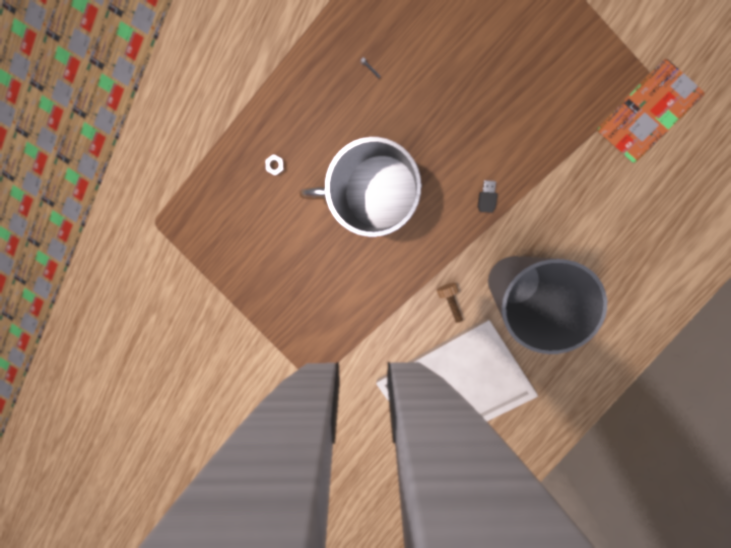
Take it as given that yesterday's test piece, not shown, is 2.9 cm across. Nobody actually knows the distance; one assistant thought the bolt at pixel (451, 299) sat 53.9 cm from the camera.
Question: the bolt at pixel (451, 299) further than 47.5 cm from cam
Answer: Nope

